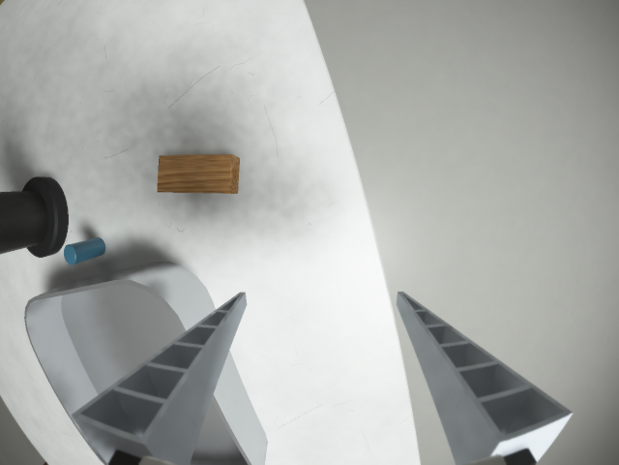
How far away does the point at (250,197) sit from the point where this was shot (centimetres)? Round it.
~23cm.
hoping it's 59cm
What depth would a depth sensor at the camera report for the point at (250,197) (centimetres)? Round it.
~23cm.
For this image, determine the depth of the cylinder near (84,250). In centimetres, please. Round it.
~20cm.
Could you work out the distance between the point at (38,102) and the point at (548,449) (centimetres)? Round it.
~287cm.
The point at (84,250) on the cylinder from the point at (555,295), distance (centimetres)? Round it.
~156cm.
